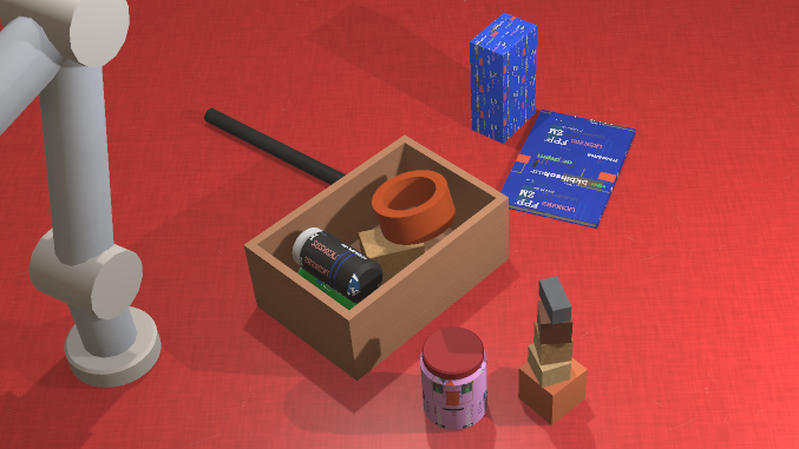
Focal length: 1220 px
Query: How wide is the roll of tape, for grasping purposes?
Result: 0.1m
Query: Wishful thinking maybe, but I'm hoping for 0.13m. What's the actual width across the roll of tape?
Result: 0.1m
